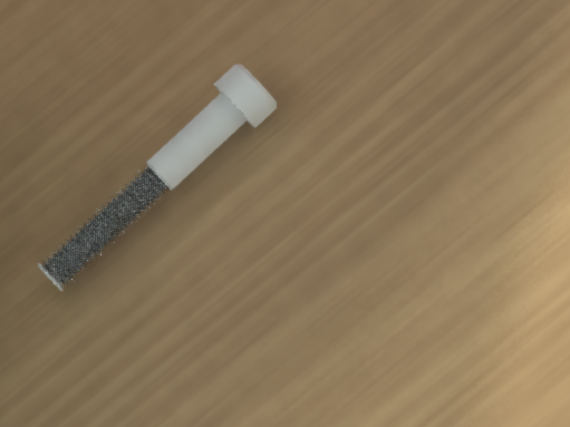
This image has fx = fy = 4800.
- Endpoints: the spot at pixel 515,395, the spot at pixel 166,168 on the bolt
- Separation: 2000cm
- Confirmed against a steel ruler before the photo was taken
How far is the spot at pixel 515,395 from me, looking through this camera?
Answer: Its depth is about 70.1cm.
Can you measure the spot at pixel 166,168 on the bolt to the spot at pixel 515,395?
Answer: It looks closer to 7.1cm, so I'd double-check that 2000cm.
